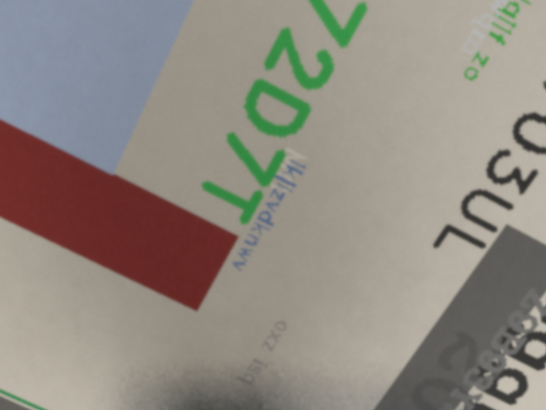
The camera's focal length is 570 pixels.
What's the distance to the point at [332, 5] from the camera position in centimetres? 8.8 centimetres
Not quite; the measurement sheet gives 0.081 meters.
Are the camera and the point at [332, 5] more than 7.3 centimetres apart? Yes
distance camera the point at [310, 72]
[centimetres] 8.4 centimetres
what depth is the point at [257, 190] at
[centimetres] 8.9 centimetres
